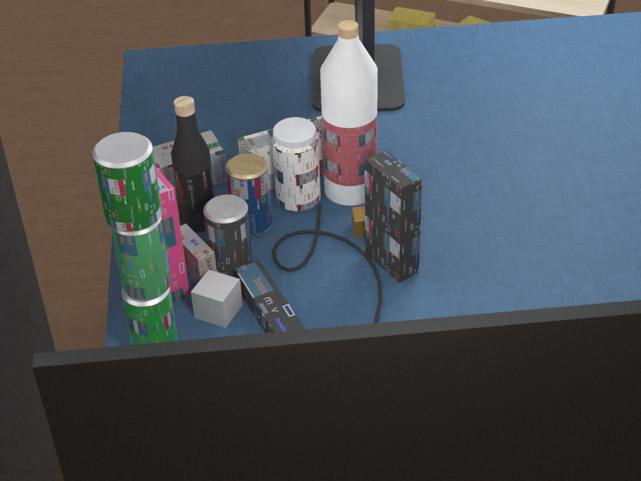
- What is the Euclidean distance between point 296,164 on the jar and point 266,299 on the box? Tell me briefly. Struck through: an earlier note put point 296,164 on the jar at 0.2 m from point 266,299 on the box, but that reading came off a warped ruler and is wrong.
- Straight line: 0.25 m.
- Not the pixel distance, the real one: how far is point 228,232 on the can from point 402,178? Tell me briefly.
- ~0.27 m
